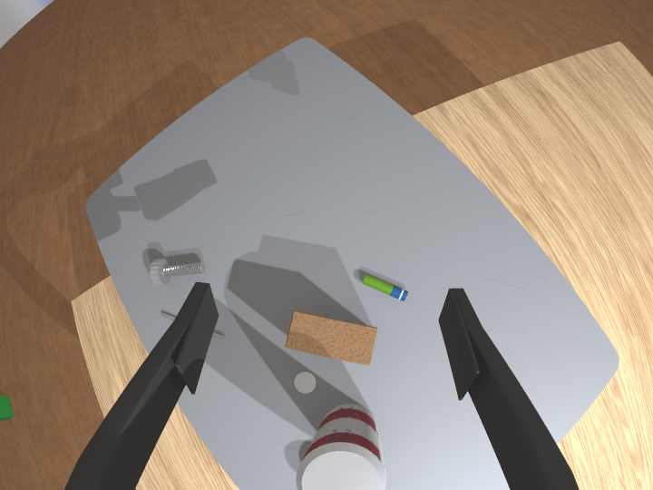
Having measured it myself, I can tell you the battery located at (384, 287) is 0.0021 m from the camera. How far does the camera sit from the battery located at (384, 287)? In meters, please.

About 0.311 m, going by the photo. Is 0.0021 m a typo?

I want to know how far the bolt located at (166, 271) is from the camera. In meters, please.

0.329 m

